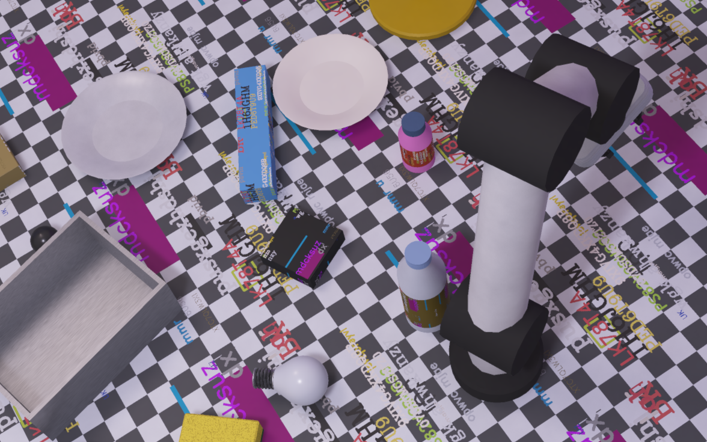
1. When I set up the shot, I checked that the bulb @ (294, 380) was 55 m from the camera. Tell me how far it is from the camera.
It looks closer to 54.9 inches, so I'd double-check that 55 m.
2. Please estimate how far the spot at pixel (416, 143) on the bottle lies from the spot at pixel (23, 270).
Approximately 20.5 inches.
